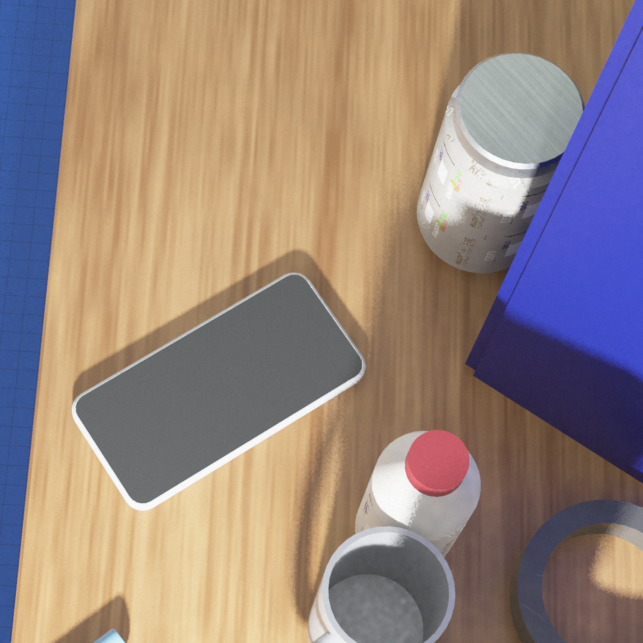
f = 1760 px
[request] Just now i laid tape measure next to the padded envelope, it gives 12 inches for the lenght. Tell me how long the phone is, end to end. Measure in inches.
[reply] About 6 inches.
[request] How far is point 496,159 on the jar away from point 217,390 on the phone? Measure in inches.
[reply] About 8 inches.
